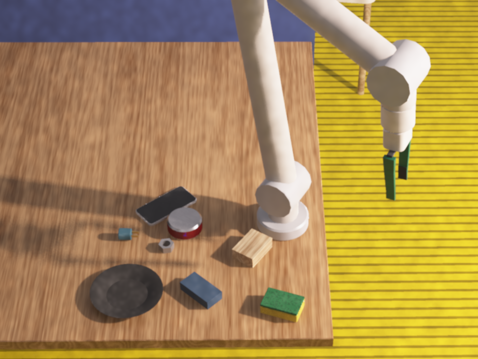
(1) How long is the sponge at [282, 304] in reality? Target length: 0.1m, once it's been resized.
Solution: 0.09m.
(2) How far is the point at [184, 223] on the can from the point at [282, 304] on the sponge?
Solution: 0.34m.
